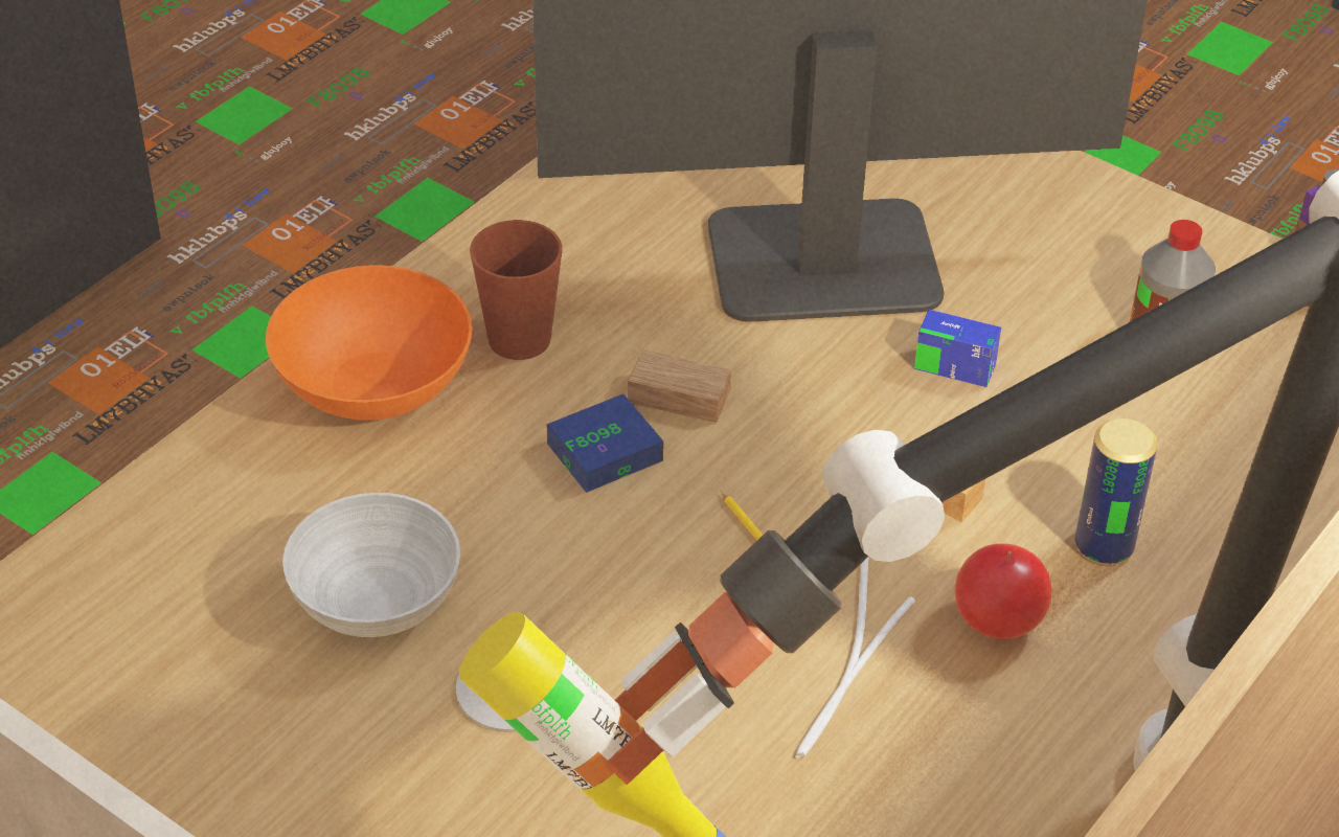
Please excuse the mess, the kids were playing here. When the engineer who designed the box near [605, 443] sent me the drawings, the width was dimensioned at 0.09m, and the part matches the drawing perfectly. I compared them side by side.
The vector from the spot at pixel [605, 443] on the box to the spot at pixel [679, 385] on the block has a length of 0.1m.
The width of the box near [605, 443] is 0.09m.
